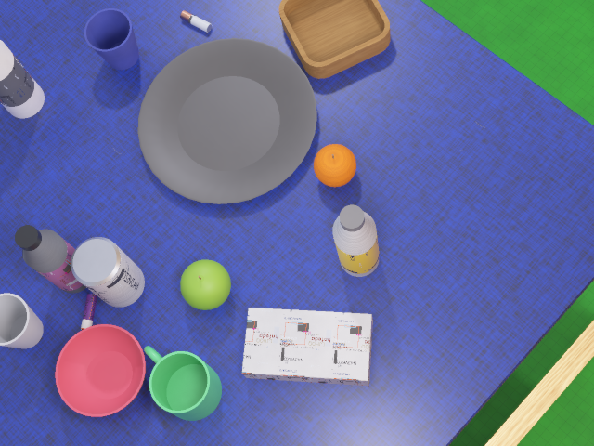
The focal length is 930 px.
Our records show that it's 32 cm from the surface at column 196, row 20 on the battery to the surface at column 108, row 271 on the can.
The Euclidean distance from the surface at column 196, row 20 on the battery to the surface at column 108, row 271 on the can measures 32 cm.
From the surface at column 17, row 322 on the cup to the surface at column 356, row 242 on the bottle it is 36 cm.
